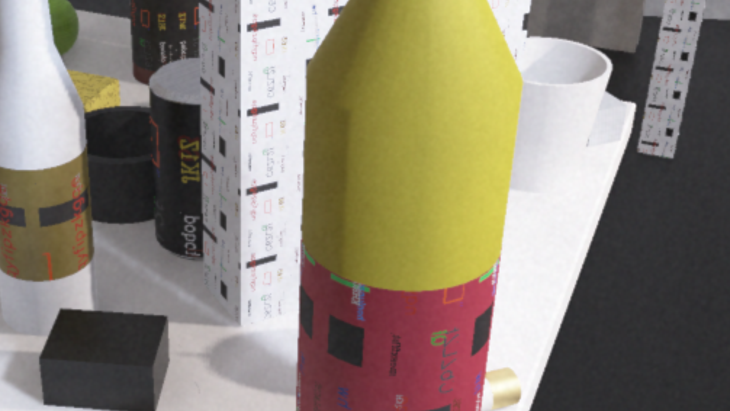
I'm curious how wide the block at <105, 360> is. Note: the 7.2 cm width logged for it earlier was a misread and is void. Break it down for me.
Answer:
Depth ≈ 66.0 cm
Edge pixels: (41, 355), (167, 365)
Apparent span = sqrt((167 - 41)^2 + (365 - 355)^2) = 126 px
Focal length ≈ 1190 px
Real span = depth * apparent span / focal length = 66.0 * 126 / 1190 = 7.0 cm
